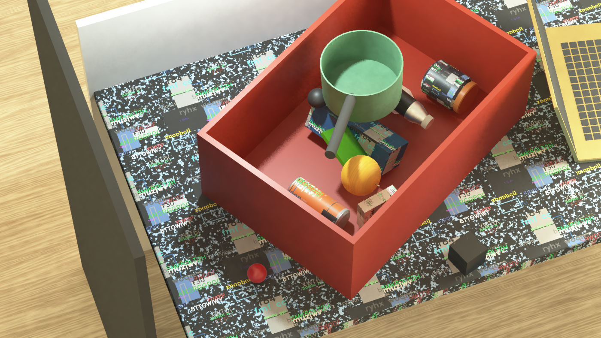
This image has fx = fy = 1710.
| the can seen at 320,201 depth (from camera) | 11.5 ft |
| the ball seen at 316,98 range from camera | 11.6 ft |
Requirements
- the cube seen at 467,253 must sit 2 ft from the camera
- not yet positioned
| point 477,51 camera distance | 11.9 ft |
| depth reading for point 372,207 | 11.4 ft |
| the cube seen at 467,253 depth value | 11.3 ft |
